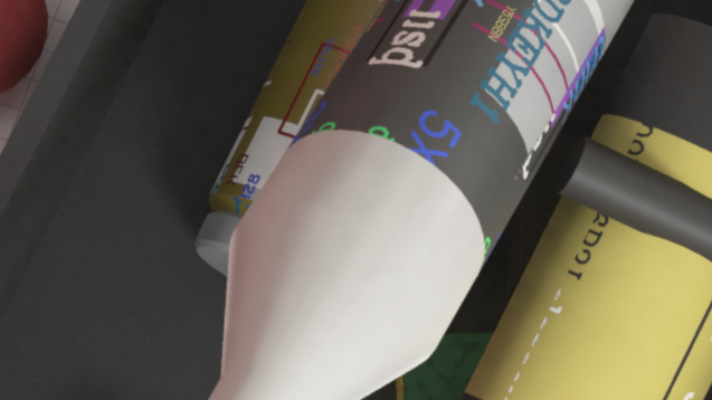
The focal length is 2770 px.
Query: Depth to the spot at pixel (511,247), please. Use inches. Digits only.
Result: 41.9
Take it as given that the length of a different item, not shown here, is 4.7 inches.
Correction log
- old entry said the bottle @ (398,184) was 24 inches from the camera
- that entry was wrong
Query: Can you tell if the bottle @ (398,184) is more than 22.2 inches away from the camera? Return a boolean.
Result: True
